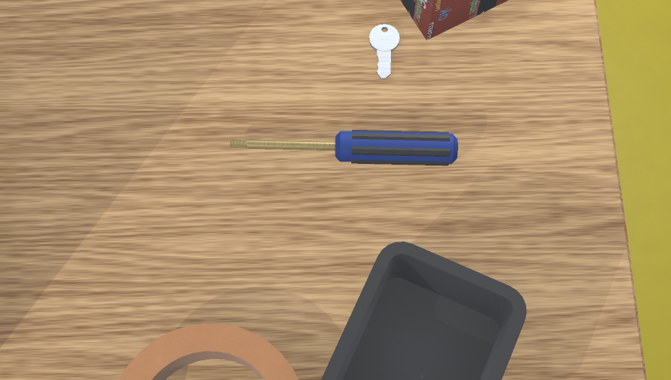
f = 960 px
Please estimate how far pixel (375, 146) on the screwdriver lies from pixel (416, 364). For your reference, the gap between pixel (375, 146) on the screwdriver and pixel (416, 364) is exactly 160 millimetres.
160 millimetres
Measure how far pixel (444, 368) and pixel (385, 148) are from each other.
164 millimetres
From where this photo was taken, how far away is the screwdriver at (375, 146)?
703 millimetres
